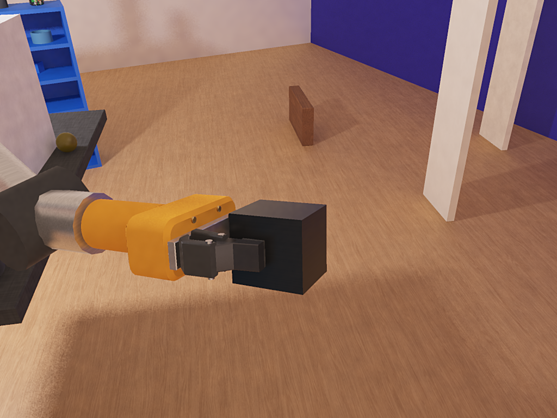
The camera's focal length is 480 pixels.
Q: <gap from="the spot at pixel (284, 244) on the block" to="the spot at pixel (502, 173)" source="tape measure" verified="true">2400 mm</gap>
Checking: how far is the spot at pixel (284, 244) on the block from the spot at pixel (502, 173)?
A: 2400 mm
